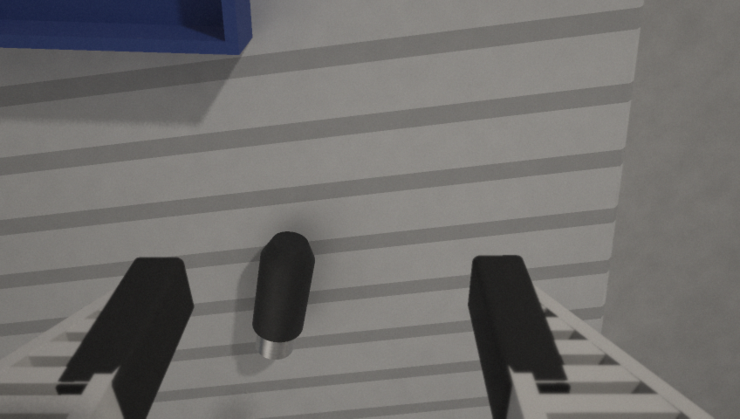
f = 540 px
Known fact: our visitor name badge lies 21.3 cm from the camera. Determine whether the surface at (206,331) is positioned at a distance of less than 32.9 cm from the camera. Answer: Yes
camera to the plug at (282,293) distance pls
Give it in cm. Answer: 19.5 cm
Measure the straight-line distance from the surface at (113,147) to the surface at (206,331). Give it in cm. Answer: 8.7 cm
